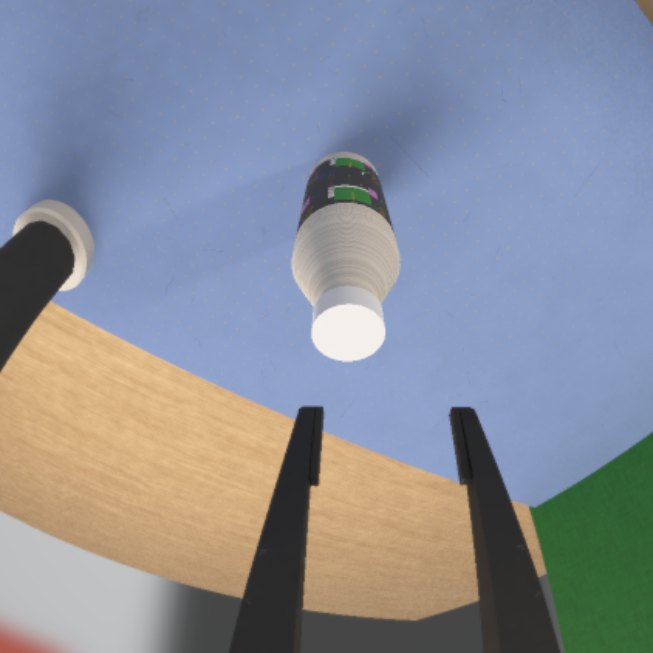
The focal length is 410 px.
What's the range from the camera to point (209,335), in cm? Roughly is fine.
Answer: The depth is 40 cm.
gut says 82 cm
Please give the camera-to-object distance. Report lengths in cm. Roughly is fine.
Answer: Roughly 40 cm from the viewpoint.
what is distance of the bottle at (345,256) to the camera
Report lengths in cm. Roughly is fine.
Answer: Estimated at 18 cm.
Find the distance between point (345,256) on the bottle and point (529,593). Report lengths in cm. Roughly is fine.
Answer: My estimate is 15 cm.
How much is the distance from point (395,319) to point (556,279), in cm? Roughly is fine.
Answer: 16 cm or so.
